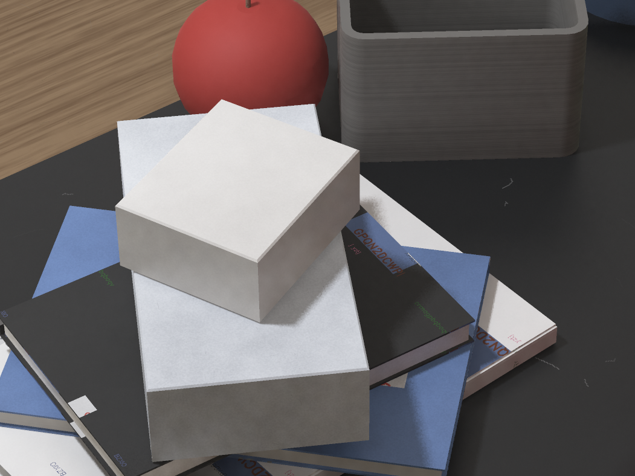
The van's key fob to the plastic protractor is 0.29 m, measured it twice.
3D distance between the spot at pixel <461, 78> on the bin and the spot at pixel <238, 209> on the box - 0.2 m
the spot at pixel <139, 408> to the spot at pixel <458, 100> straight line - 0.24 m
